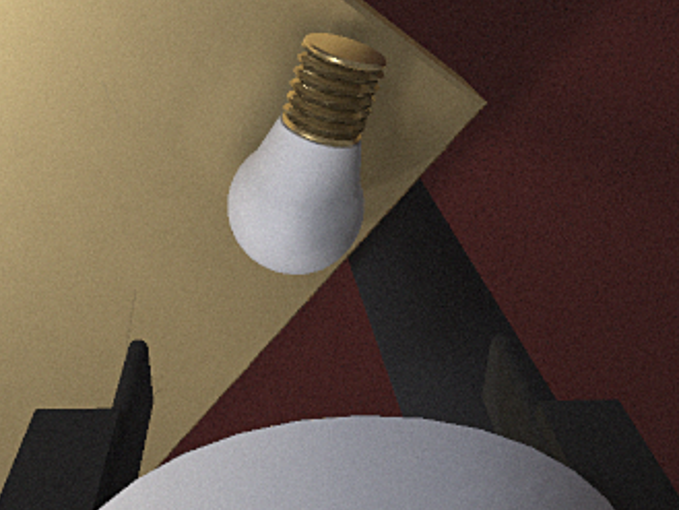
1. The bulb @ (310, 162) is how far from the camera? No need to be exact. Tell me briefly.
Close to 8 in.
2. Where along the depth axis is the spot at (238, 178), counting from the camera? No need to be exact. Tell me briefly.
Maybe 8 in.
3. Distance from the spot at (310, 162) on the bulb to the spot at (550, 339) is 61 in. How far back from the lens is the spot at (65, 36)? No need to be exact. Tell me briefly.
8 in from the camera.
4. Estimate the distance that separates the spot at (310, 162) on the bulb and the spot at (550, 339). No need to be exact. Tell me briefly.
Based on your figure, 61 in.
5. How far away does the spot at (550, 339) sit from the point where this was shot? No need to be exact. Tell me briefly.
65 in from the camera.
